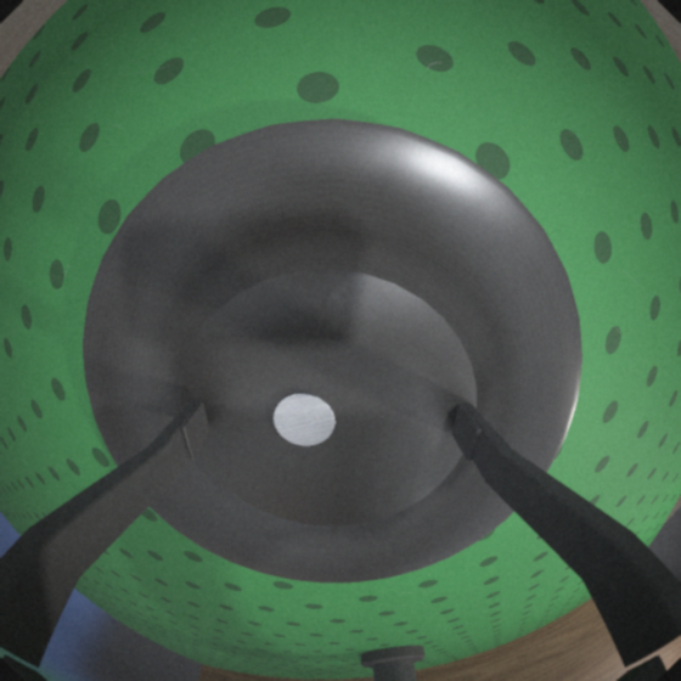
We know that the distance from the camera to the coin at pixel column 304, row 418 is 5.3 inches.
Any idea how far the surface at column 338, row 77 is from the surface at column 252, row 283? 4.2 inches
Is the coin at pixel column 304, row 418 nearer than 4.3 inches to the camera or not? nope
